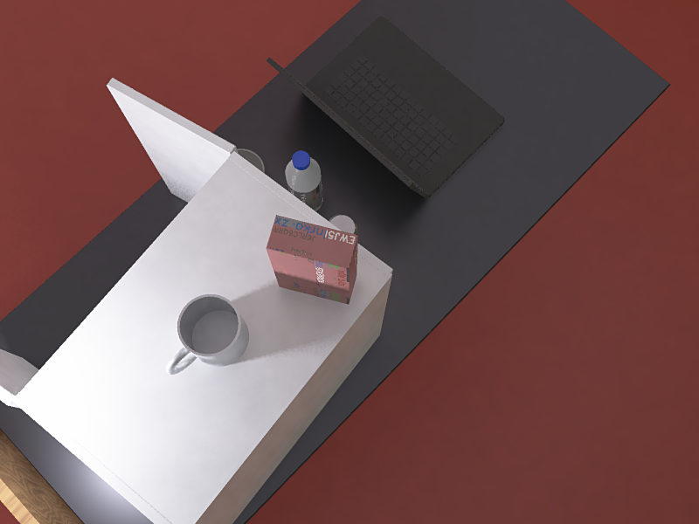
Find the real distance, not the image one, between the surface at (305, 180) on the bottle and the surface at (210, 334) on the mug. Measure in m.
approximately 0.435 m

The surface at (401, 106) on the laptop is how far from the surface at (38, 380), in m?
approximately 0.869 m

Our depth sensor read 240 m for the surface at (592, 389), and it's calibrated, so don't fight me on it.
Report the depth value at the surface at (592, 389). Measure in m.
About 2.337 m, going by the photo. Is 240 m a typo?

